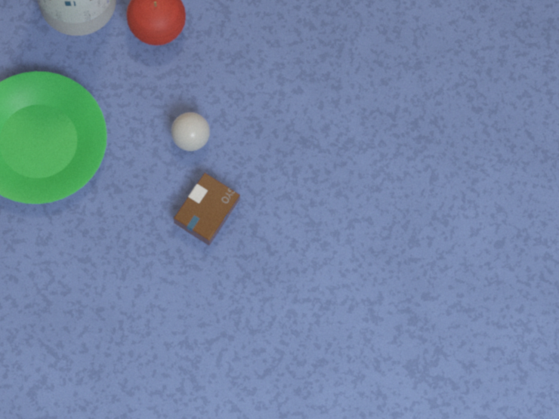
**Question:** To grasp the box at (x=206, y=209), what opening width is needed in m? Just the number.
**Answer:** 0.05

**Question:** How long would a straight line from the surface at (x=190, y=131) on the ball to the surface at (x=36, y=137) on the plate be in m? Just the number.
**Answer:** 0.17

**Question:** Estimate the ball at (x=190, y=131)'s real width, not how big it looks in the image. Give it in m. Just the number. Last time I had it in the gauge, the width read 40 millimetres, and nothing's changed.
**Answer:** 0.04

